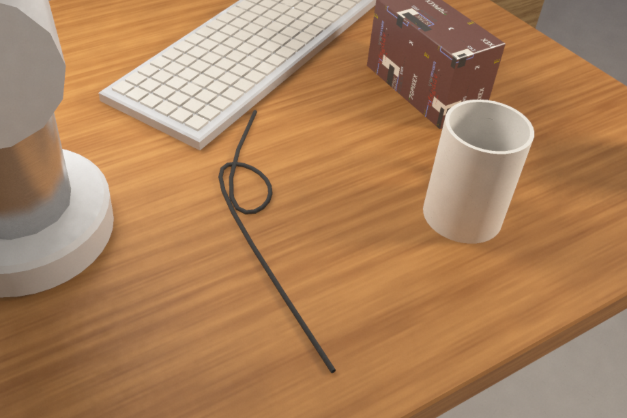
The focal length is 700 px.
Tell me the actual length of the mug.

It measures roughly 0.117 m.

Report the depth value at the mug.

0.535 m.

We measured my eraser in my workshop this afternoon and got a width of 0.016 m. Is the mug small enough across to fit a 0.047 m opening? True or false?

False

